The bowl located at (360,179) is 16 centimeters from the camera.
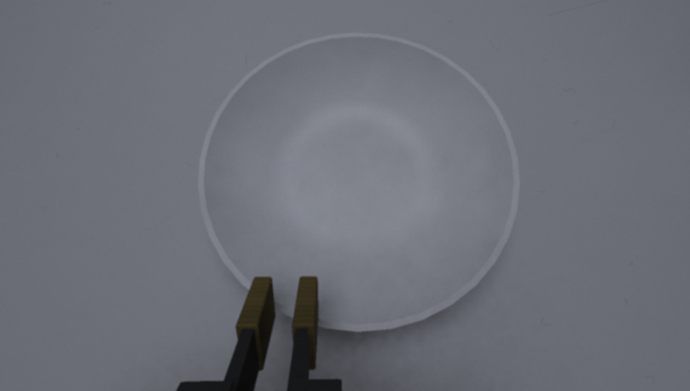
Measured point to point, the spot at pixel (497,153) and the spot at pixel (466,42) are 9 centimeters apart.
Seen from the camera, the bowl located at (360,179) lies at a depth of 16 centimeters.
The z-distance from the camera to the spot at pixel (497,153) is 14 centimeters.
